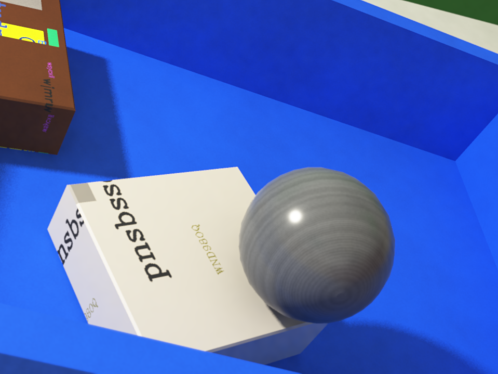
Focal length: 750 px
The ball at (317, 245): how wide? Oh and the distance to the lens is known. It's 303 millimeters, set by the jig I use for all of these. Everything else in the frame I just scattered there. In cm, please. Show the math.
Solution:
Distance from the camera ≈ 30.3 cm (given)
Opposite edges: (239, 245), (394, 245)
Apparent size = 394 - 239 = 155 px
Physical size = distance from the camera · apparent size / focal length = 30.3 · 155 / 750 = 6.3 cm
